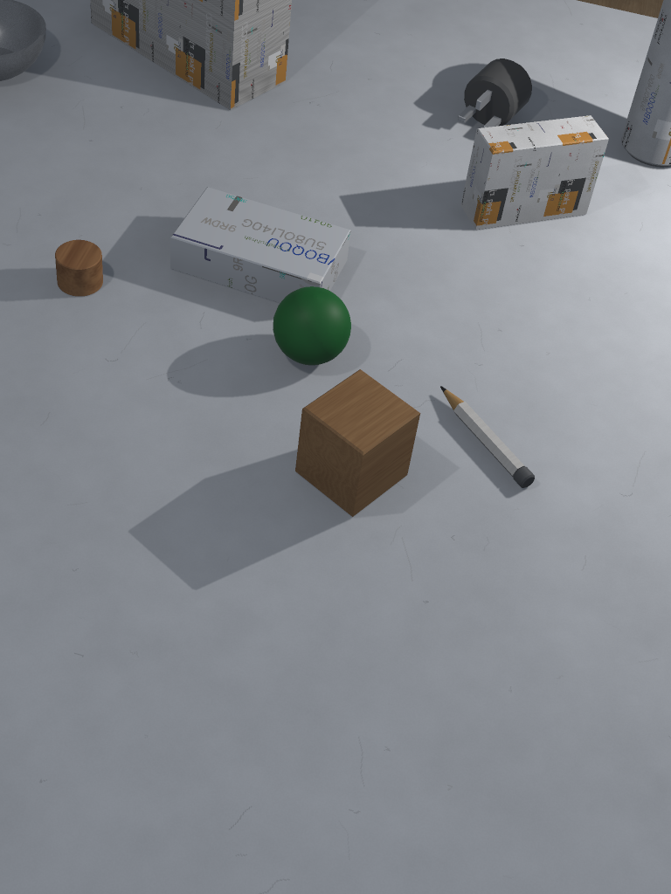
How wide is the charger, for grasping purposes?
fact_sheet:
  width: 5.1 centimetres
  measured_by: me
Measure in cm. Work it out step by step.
Actual span ~ 5.1 cm (given)
Answer: 5.1 cm
